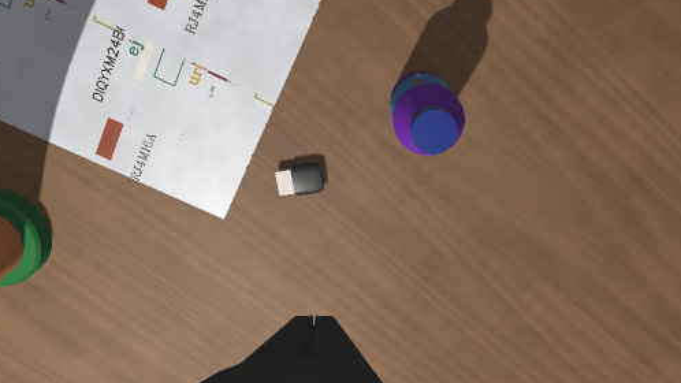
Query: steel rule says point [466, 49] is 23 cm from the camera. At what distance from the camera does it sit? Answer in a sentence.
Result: In camera coordinates, point [466, 49] has a depth of 23 cm.
